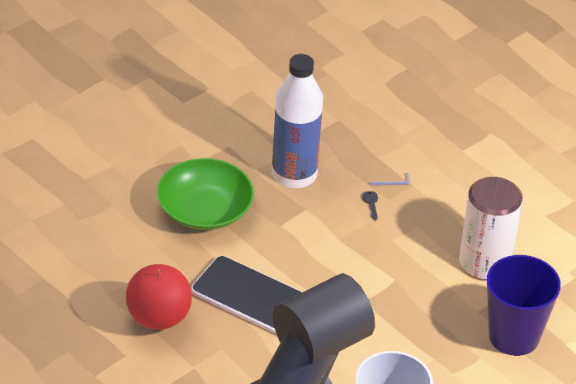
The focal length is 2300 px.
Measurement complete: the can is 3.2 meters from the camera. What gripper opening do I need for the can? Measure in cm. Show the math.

Depth ≈ 320.0 cm (as stated)
Edges: (463, 224), (517, 231)
Size in the image = √((517 - 463)² + (231 - 224)²) = 54 px
Real size = depth × size in the image / focal length = 320.0 × 54 / 2300 = 7.5 cm
